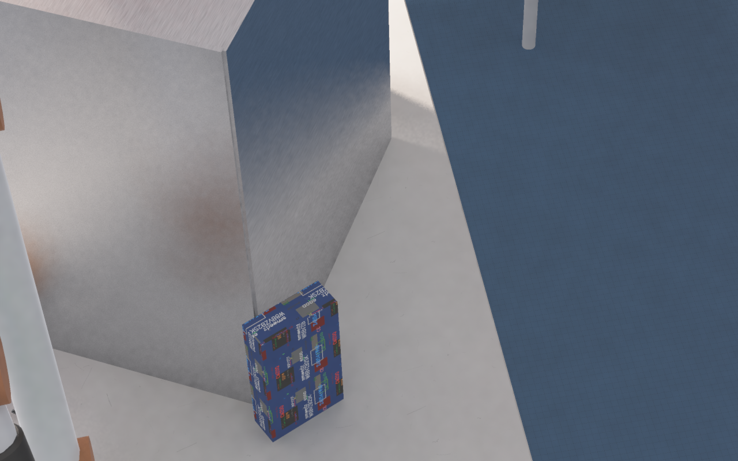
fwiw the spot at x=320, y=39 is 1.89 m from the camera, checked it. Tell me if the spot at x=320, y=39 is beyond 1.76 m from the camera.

yes

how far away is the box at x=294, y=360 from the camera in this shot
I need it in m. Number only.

1.93

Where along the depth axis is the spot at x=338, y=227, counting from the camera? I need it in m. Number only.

2.16

